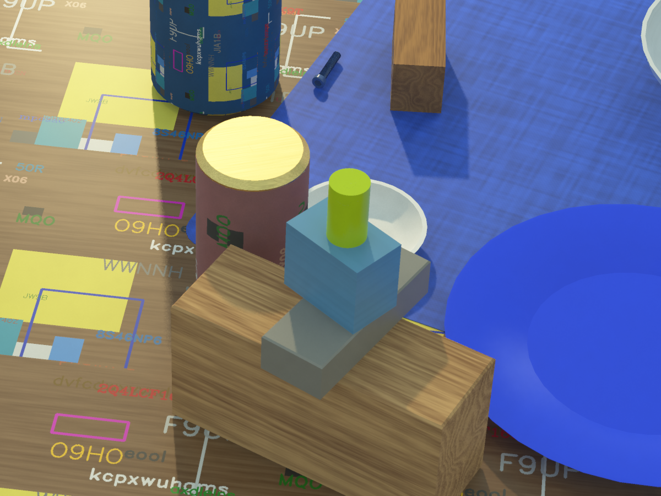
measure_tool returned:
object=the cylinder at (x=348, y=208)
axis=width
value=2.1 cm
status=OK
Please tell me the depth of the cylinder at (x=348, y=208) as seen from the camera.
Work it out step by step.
Physical size ≈ 2.1 cm (your figure)
Opposite edges: (328, 207), (368, 209)
Size in pixels = √((368 - 328)² + (209 - 207)²) = 40 px
Focal length ≈ 2170 px
Distance = focal length · physical size / size in pixels = 2170 · 2.1 / 40 = 113.9 cm
